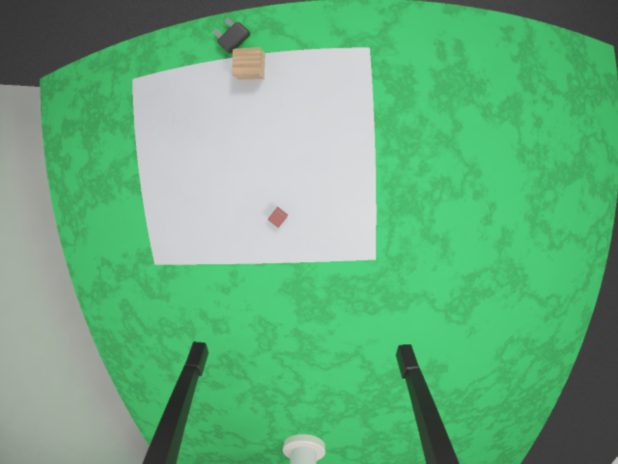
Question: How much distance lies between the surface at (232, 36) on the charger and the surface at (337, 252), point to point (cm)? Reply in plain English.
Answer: Approximately 33.1 cm.

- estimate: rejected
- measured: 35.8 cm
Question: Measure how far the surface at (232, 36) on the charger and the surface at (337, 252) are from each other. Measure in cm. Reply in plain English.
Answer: The answer is 35.8 cm.

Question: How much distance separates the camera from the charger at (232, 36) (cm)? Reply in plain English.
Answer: Depth: 37.5 cm.

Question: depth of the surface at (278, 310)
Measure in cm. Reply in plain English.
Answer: 51.3 cm.

